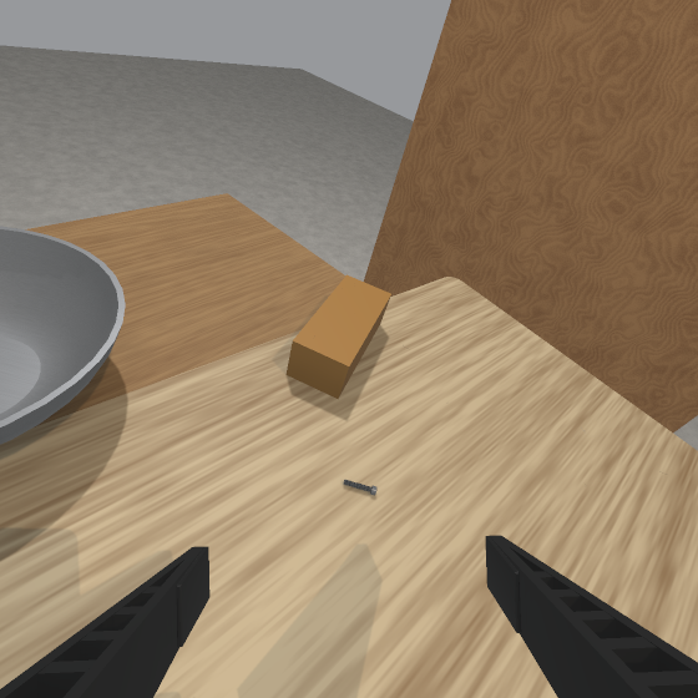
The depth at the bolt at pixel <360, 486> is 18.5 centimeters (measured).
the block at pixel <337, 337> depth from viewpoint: 22 centimeters.
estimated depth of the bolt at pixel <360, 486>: 18.5 centimeters.
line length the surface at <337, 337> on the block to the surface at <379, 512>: 9.2 centimeters.
